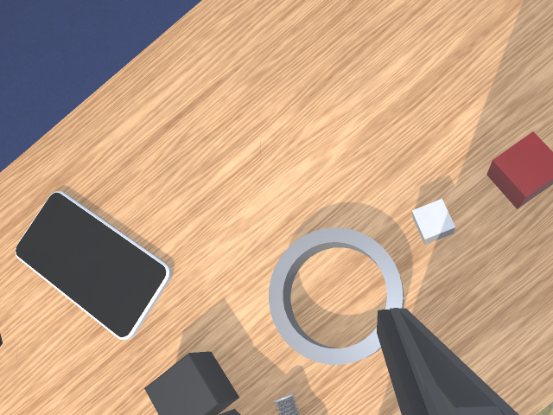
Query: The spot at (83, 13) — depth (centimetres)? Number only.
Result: 152
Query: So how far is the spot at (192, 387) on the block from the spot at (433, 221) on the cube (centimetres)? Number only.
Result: 20.7
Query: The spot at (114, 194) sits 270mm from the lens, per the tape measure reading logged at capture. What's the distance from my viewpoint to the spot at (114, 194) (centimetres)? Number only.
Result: 27
